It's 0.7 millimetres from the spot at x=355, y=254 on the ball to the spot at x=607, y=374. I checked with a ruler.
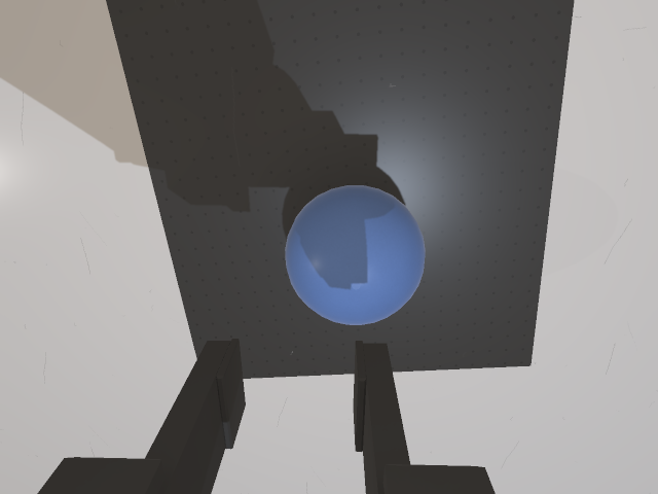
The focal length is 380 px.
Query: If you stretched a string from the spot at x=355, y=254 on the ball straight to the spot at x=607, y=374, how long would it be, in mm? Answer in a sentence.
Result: 0.7 millimetres can't be right. It looks like about 206 millimetres.
